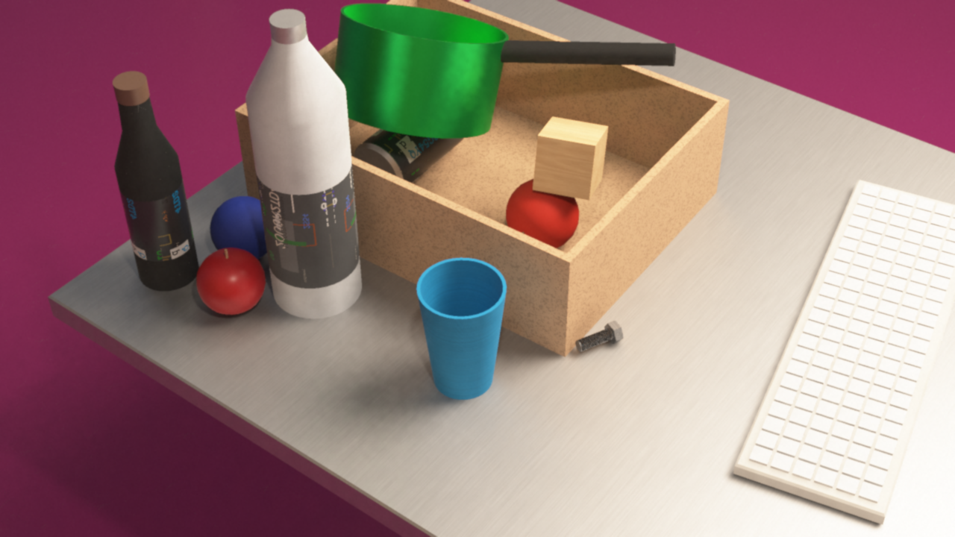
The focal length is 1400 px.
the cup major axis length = 0.13 metres
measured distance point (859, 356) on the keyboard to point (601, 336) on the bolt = 0.24 metres
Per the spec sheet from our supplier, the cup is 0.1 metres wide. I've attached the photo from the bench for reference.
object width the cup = 0.1 metres
